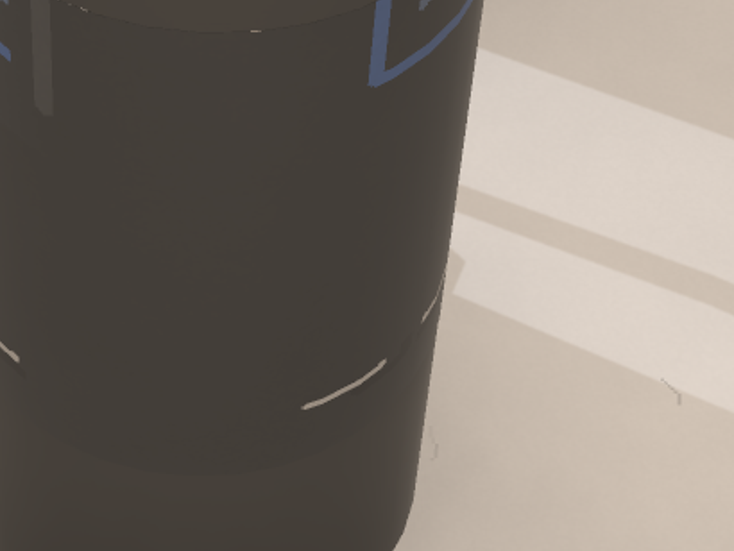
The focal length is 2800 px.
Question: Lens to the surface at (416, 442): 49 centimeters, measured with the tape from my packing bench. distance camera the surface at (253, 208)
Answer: 39.8 centimeters

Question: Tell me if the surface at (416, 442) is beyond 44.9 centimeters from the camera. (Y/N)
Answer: Y

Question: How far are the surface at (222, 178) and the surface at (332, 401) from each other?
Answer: 6.4 centimeters

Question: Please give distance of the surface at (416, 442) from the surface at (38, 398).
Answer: 7.5 centimeters

